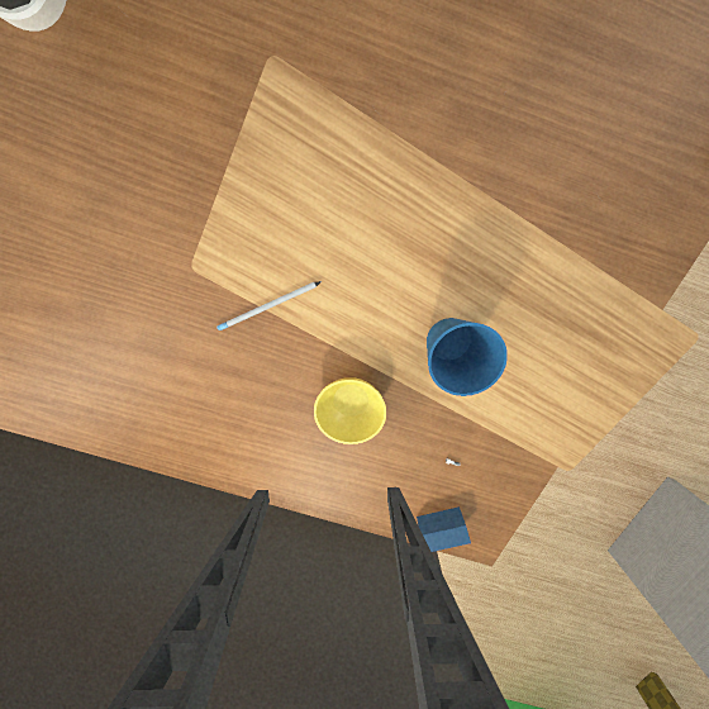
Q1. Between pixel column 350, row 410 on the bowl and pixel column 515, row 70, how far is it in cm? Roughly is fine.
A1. ~42cm

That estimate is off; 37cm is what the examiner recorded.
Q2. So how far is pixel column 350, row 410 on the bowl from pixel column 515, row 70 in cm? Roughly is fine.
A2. 37cm

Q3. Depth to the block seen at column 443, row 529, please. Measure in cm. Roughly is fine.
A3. ~42cm

